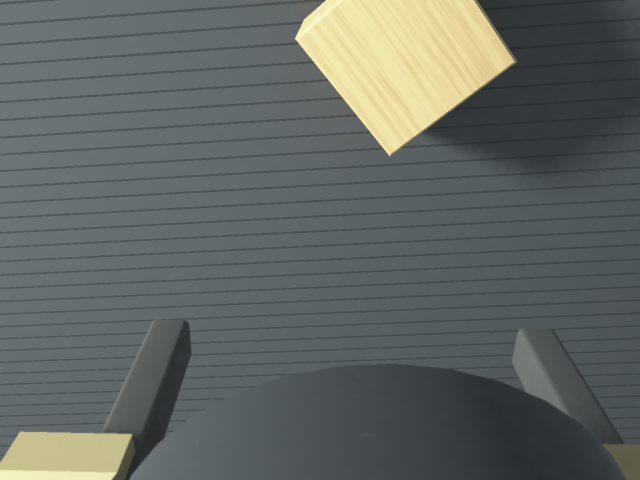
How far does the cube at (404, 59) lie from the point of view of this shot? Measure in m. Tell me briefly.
I'd say 0.21 m.

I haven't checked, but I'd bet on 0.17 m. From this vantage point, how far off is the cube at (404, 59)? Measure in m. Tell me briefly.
It's 0.21 m away.

